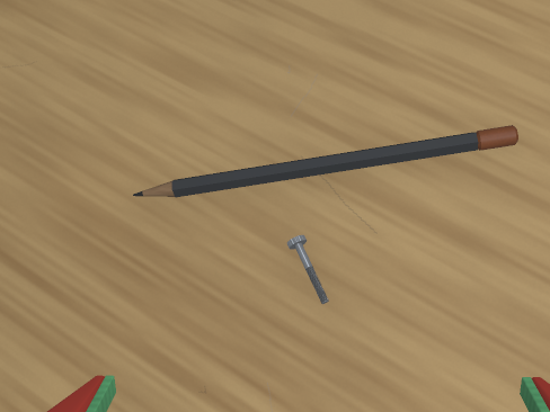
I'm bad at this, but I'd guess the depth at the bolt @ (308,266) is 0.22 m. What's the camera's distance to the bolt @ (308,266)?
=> 0.226 m
